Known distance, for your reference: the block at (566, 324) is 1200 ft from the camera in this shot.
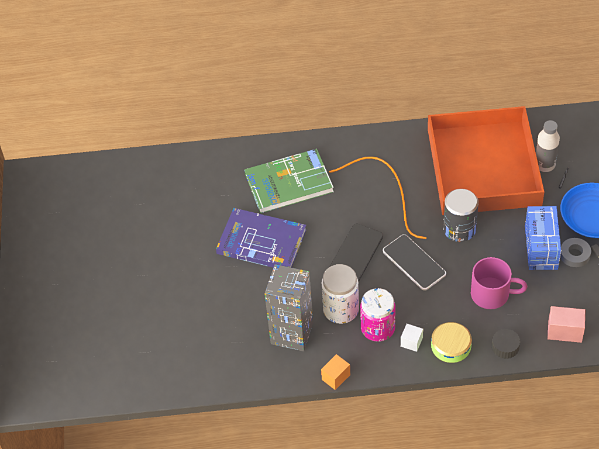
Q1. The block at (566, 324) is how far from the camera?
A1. I think there's been a mix-up: it looks like 10.1 ft, not 1200 ft.

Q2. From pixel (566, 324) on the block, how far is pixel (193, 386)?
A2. 2.6 ft

